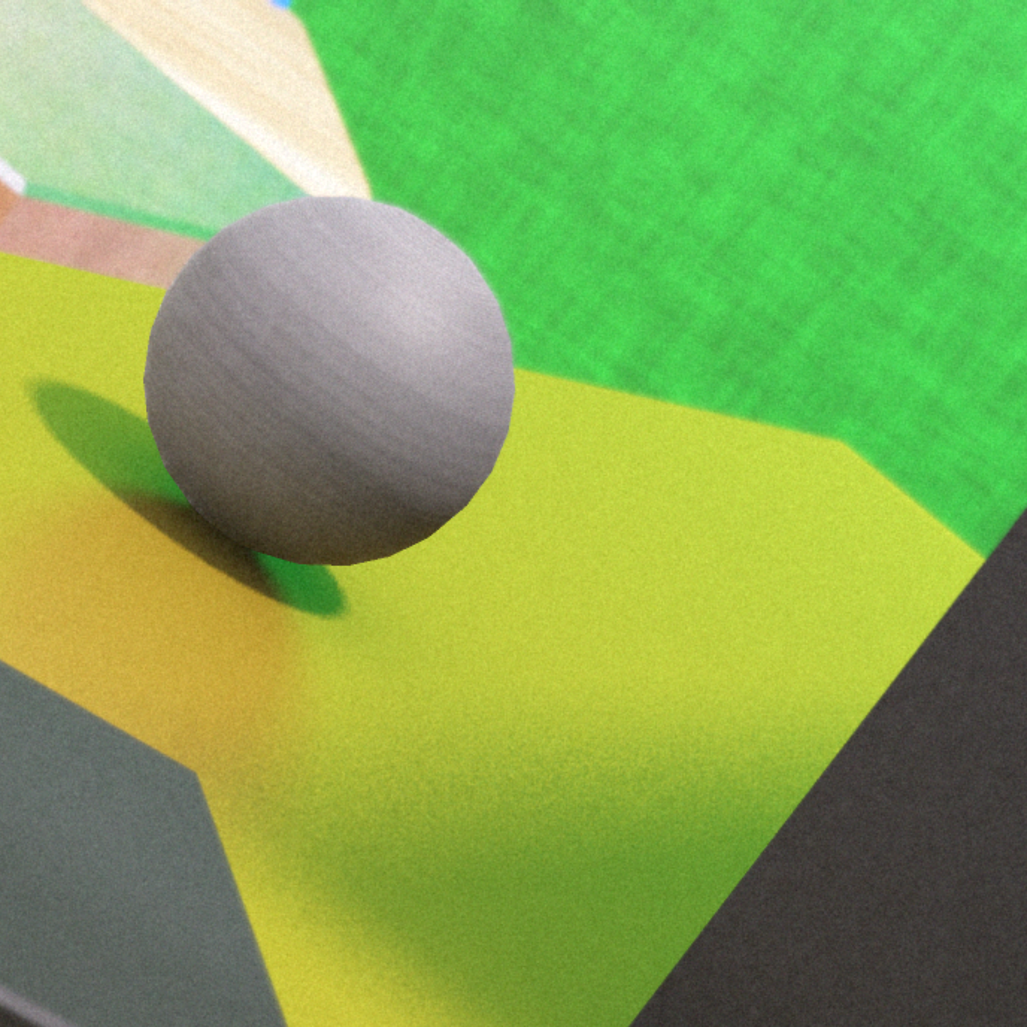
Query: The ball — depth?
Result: Somewhere near 0.55 m.
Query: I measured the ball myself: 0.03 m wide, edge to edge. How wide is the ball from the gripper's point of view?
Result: The answer is 0.03 m.
